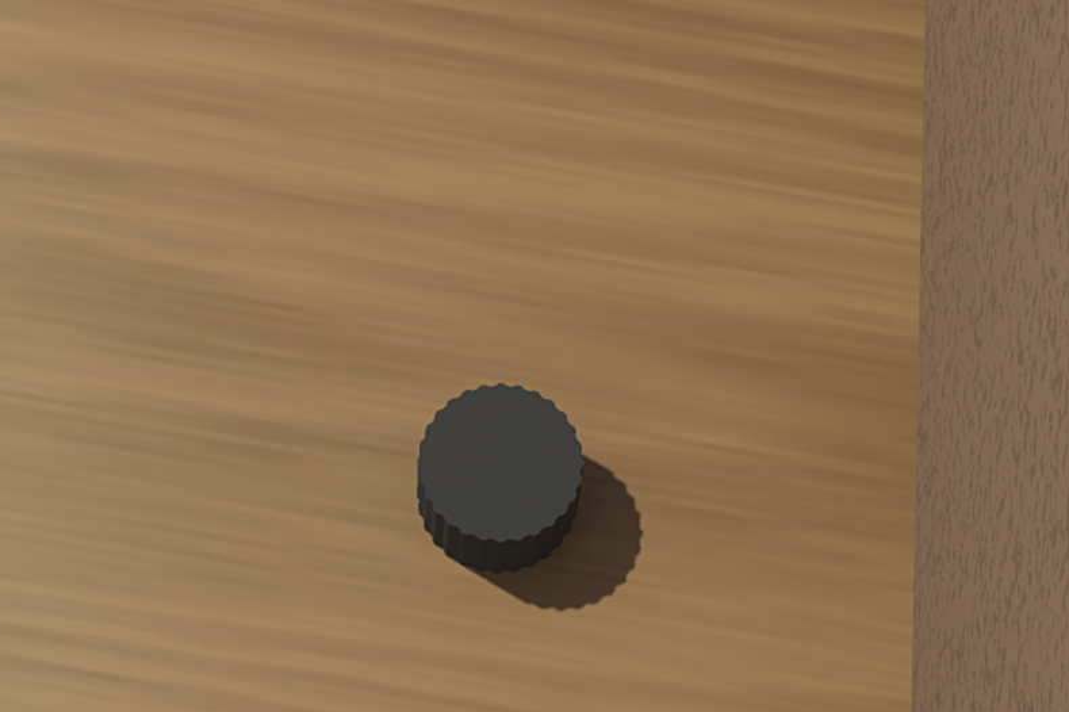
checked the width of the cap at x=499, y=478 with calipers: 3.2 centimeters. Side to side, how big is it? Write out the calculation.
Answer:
Physical span ≈ 3.2 cm, as given
No estimate is needed, so the answer is 3.2 cm.
